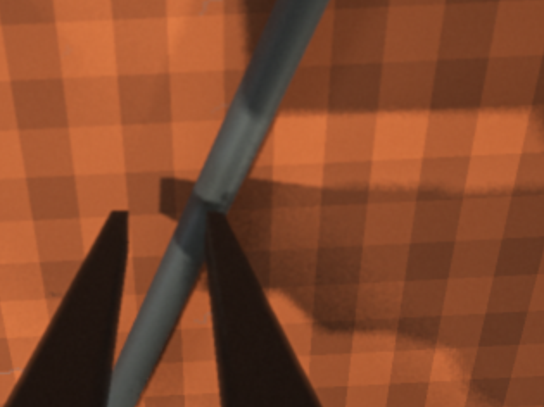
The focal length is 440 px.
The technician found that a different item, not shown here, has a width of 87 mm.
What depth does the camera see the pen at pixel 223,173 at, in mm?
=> around 87 mm
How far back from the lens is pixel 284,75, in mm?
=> around 81 mm
